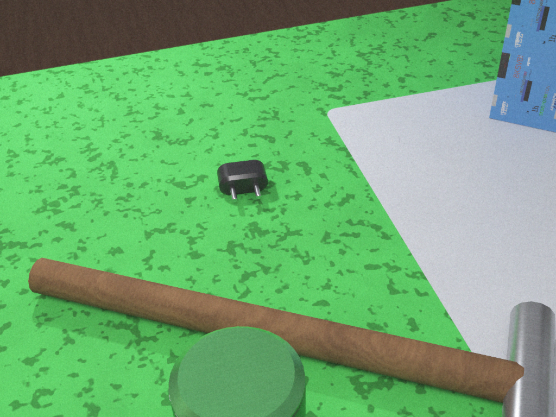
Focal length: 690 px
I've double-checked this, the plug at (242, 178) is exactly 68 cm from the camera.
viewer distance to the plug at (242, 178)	68 cm
